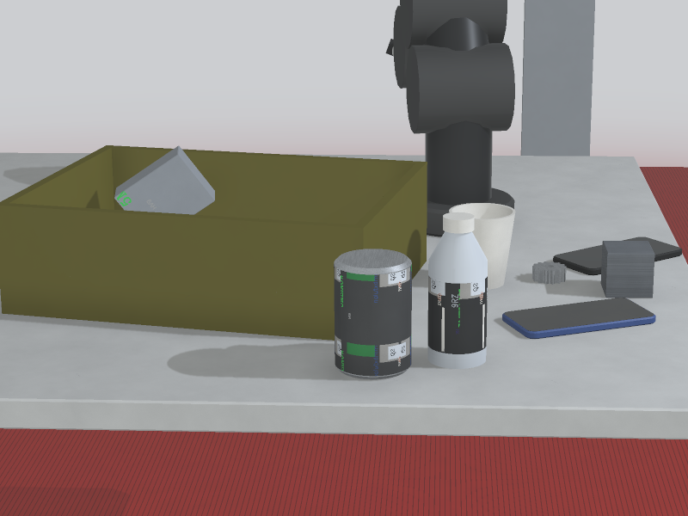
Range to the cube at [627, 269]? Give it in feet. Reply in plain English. The distance from the camera to the cube at [627, 269] is 5.8 ft.
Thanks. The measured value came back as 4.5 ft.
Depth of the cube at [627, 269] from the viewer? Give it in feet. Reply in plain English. Seen from the camera, the cube at [627, 269] lies at a depth of 4.5 ft.
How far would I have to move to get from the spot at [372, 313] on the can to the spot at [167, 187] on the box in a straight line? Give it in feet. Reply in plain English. In the real scene, the spot at [372, 313] on the can and the spot at [167, 187] on the box are separated by 1.2 ft, point to point.
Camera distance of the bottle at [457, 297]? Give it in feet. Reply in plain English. The z-distance from the camera to the bottle at [457, 297] is 3.9 ft.
